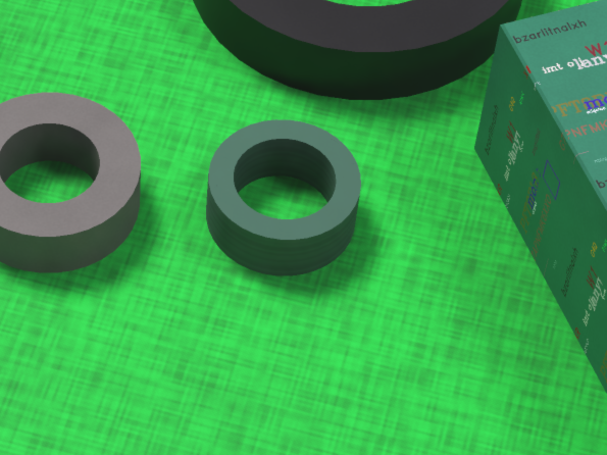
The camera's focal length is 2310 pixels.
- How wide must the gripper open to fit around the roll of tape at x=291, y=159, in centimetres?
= 4.7
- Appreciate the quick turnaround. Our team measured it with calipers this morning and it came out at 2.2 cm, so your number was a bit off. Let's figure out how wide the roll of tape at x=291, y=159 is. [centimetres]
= 2.2
